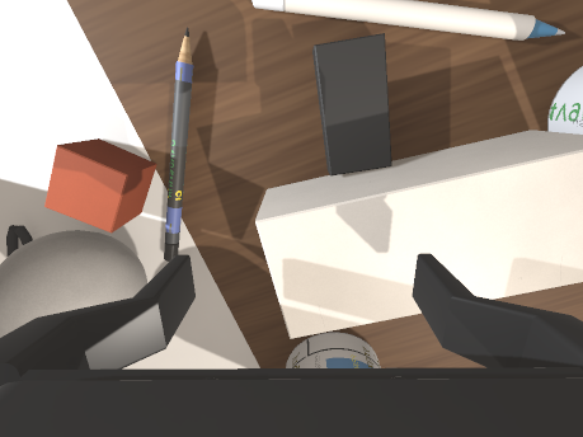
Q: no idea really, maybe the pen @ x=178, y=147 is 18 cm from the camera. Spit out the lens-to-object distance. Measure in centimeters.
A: Approx. 16.2 cm
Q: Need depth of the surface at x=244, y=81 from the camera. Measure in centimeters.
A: Approx. 15.8 cm
